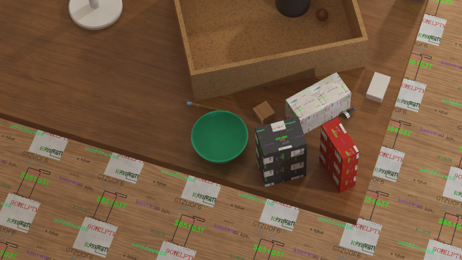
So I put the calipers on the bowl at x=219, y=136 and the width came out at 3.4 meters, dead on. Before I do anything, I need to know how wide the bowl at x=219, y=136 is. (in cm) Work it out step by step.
3.4 meters can't be right, so I'll go by the picture.
Depth ≈ 263.6 cm
Edges: (191, 137), (247, 137)
Apparent size = 247 − 191 = 56 px
Focal length ≈ 1190 px
Physical size = depth × apparent size / focal length = 263.6 × 56 / 1190 = 12.4 cm
